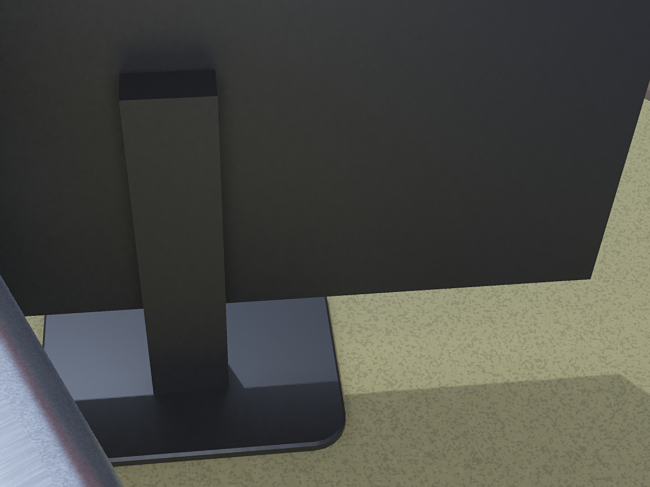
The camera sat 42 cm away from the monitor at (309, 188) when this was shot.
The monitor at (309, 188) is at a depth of 42 cm.
